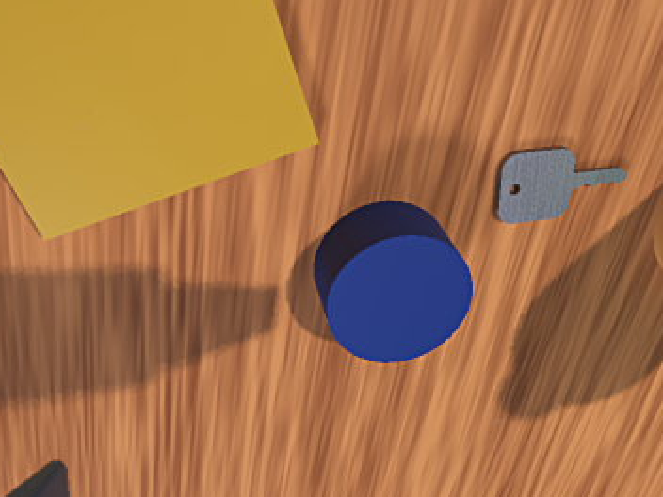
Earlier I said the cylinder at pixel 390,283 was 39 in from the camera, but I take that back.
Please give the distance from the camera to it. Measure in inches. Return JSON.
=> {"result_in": 8.9}
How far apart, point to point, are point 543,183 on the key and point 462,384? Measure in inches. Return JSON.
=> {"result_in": 3.5}
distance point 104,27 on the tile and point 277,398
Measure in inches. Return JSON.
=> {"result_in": 5.7}
